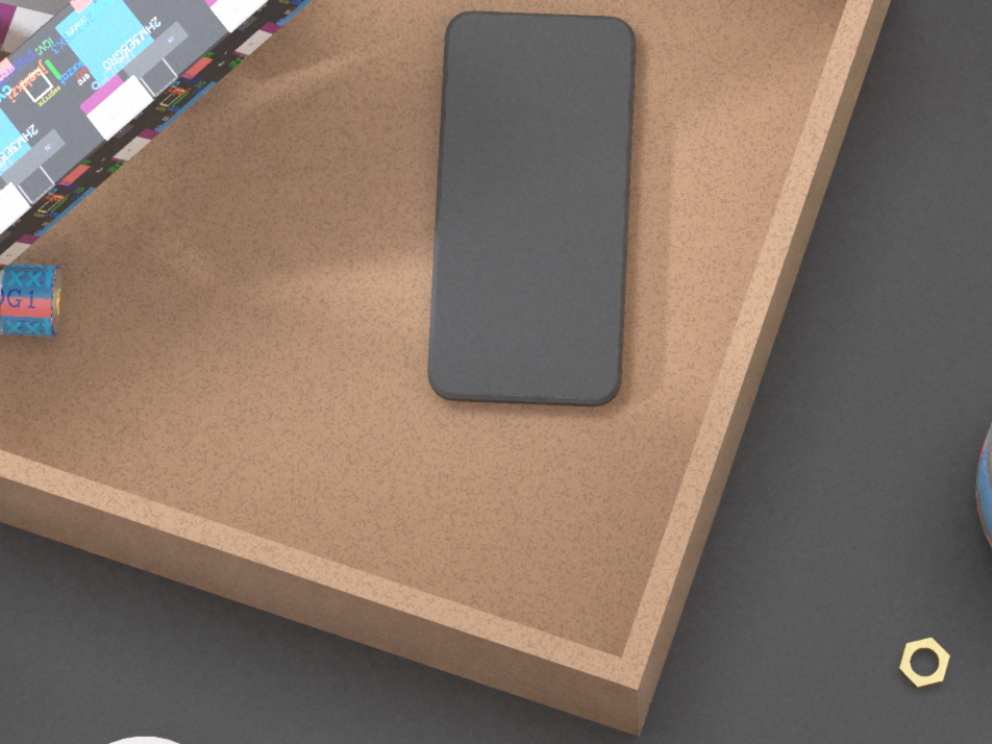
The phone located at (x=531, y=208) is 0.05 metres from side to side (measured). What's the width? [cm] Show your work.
True span = 5.0 cm (as stated)
No estimate is needed, so the answer is 5.0 cm.
